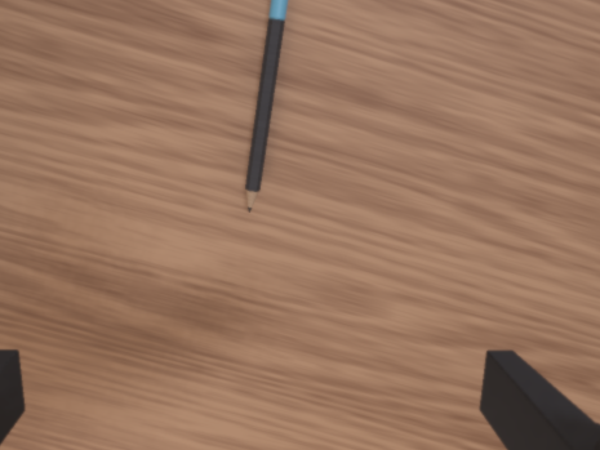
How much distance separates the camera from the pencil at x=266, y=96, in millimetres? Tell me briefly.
Looks like 354 mm.
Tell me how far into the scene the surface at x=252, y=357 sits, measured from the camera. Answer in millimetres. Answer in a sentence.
It's roughly 418 mm from the lens.
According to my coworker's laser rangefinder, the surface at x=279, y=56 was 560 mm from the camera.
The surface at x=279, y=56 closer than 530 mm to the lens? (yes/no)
No
